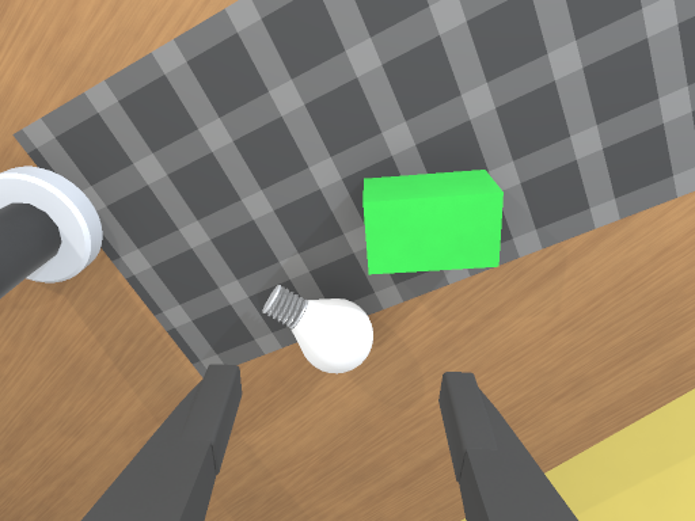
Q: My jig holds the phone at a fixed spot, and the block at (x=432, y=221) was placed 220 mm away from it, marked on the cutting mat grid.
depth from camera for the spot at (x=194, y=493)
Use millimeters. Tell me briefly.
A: The depth is 77 millimeters.
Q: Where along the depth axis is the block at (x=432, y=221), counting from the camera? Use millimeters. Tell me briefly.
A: Depth: 220 millimeters.
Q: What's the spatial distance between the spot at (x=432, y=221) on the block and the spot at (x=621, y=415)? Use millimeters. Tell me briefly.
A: Straight line: 217 millimeters.
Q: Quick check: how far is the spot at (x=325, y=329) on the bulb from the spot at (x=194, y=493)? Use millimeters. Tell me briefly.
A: 176 millimeters
